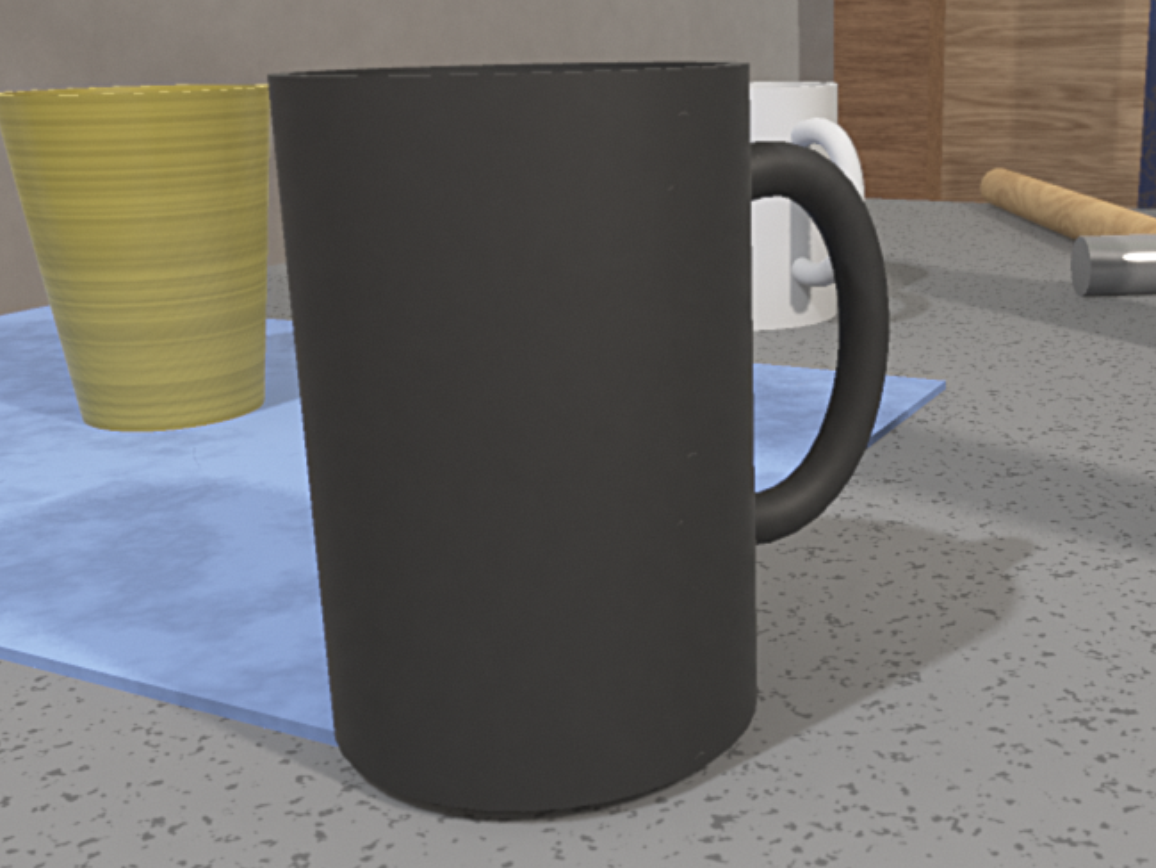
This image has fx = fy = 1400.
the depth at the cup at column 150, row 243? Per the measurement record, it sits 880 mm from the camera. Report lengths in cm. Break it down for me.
Distance from the camera = 88.0 cm (from the question)
So the depth is 88.0 cm.
